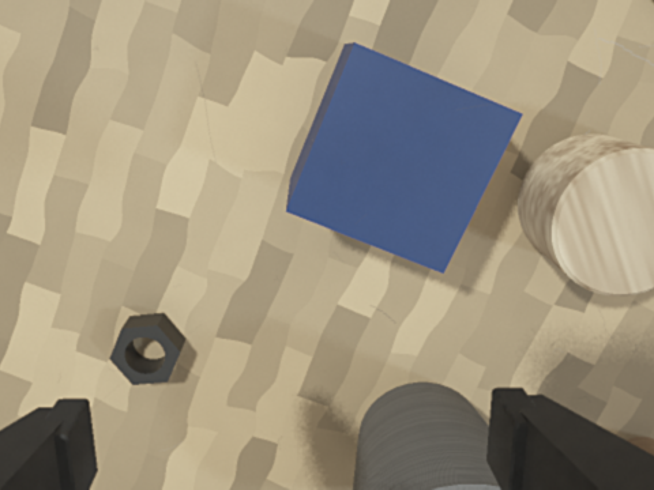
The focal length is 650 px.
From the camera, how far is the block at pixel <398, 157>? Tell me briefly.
Its depth is about 199 millimetres.
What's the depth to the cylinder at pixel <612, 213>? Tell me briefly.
Depth: 221 millimetres.
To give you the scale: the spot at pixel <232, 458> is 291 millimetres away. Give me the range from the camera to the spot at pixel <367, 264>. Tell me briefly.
The depth is 266 millimetres.
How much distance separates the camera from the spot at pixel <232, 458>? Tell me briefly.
Based on your figure, 291 millimetres.
